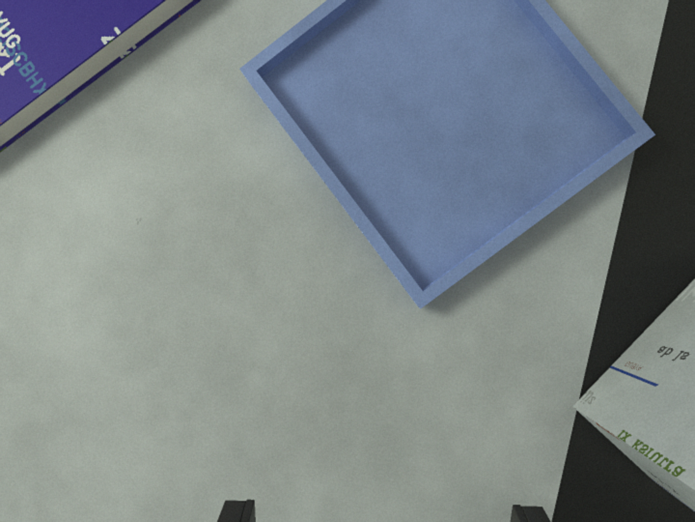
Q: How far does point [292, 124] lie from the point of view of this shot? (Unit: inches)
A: 7.1 inches
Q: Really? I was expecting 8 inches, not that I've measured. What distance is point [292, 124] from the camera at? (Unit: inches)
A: 7.1 inches
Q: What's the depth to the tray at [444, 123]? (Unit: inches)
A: 7.2 inches
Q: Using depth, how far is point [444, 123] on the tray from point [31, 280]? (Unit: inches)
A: 7.3 inches
